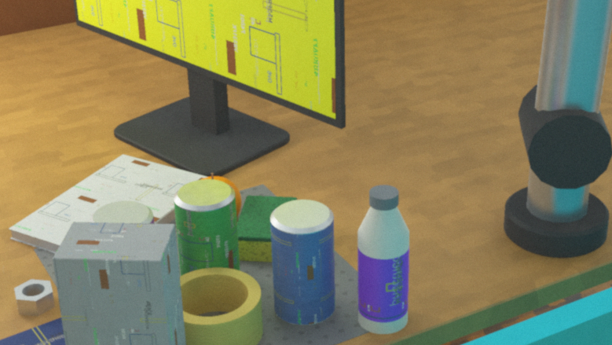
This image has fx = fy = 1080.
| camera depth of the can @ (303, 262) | 1117mm. |
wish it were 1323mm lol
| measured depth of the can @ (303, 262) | 1117mm. |
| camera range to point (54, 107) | 1670mm. |
